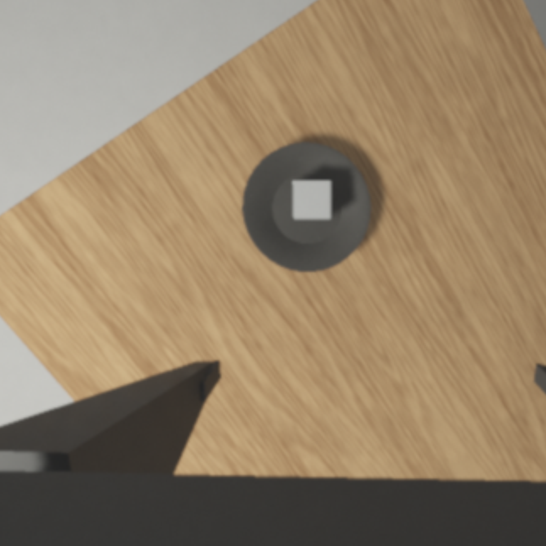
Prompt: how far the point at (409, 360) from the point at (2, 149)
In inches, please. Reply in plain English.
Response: approx 49.9in

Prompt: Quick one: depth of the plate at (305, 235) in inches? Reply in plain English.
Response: Around 17.2in.

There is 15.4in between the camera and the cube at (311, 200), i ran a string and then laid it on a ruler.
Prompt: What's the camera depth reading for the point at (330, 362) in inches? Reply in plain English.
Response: Depth: 18.3in.

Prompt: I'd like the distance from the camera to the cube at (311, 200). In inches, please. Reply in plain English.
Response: The camera is 15.4in from the cube at (311, 200).

